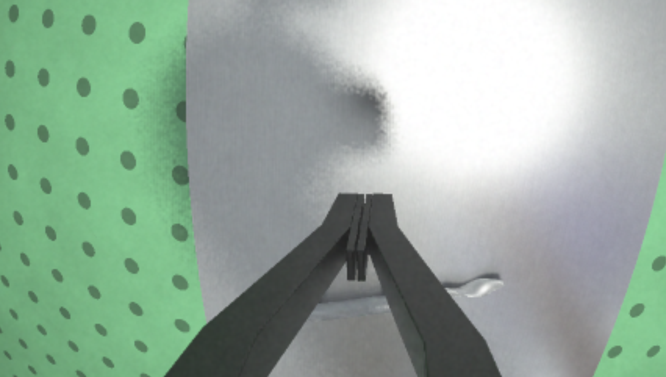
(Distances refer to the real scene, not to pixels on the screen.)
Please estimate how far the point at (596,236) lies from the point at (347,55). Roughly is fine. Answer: 0.17 m
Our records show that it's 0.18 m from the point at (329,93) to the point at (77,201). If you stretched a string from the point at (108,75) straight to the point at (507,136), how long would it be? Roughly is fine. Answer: 0.22 m
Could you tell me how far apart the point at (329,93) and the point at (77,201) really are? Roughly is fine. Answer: 0.18 m
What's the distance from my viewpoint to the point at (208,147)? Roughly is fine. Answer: 0.22 m
